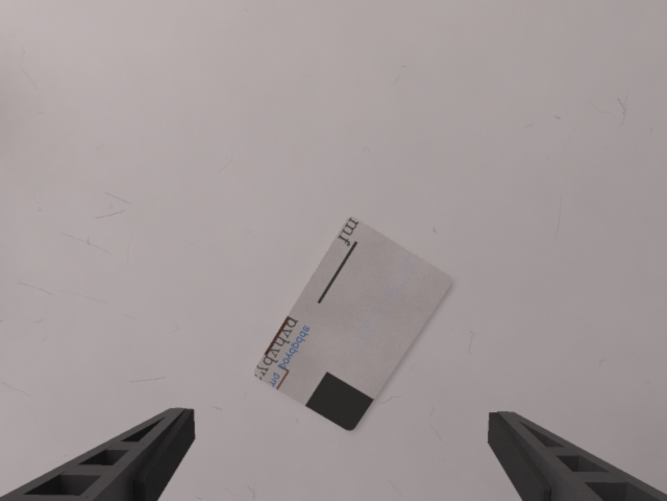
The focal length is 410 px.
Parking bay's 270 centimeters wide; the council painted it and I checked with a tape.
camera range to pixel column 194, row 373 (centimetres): 19.2
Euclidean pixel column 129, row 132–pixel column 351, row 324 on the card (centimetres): 12.8
